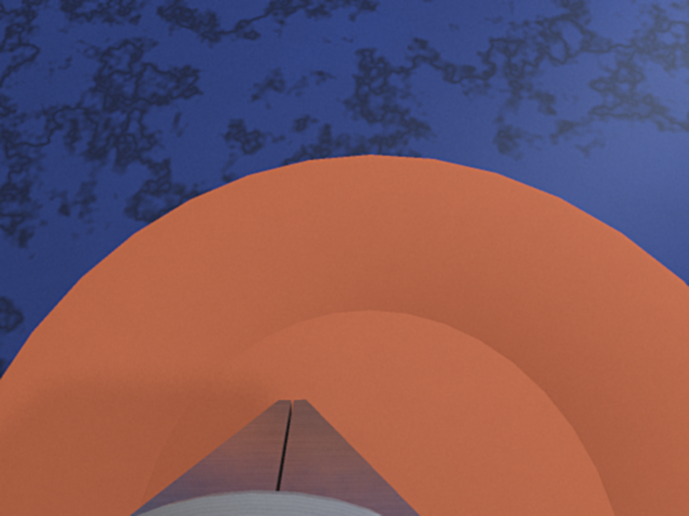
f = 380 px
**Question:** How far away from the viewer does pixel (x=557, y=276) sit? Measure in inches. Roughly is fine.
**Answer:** It's roughly 4in from the lens.

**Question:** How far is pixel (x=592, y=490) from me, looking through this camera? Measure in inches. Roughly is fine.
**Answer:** Roughly 4in from the viewpoint.

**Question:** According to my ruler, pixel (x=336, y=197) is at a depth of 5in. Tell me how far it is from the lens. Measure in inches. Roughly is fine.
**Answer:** 5in, going by the figure you gave.

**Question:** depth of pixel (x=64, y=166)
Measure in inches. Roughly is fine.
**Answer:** That's 6in.

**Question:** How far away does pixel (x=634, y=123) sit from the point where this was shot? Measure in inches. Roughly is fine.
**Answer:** The depth is 6in.

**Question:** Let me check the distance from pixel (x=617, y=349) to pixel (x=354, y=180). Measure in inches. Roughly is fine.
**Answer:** It comes to 4in.

